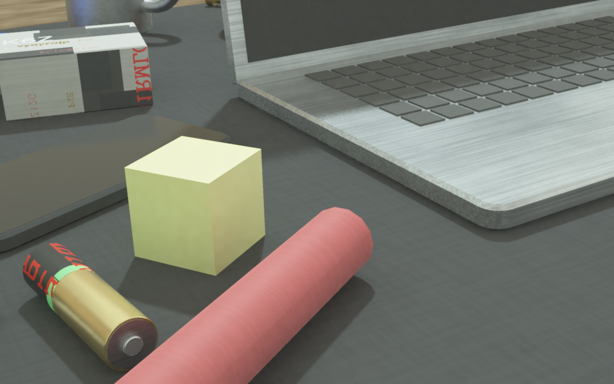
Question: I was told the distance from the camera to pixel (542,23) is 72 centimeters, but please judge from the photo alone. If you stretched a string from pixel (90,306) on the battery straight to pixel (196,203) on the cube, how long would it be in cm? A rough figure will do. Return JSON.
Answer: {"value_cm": 6}

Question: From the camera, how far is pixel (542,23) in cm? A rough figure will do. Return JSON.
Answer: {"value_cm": 63}

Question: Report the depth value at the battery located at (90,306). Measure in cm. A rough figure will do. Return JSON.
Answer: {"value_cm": 27}

